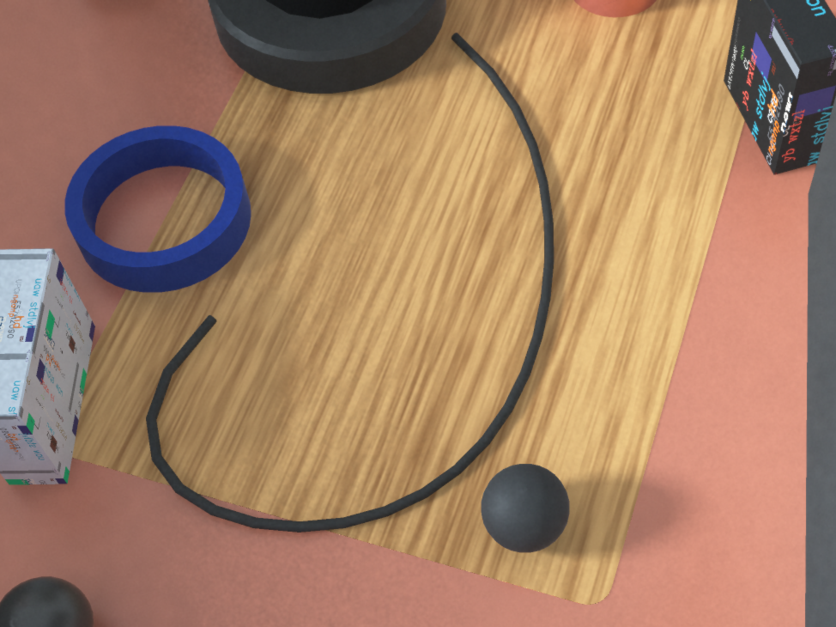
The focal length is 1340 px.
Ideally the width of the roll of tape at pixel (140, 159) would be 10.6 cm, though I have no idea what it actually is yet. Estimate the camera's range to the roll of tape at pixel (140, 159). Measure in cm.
74.6 cm

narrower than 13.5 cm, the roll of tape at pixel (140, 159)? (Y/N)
Y

